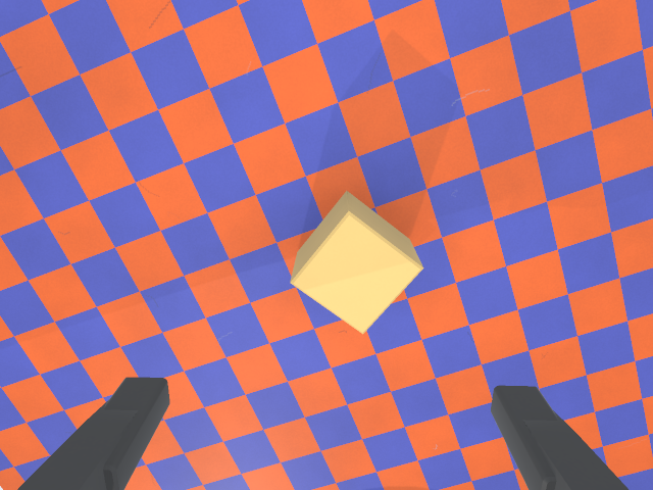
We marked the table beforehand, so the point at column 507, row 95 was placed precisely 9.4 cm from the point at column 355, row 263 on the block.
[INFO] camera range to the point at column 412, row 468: 25.1 cm
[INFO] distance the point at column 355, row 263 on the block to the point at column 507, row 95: 9.4 cm
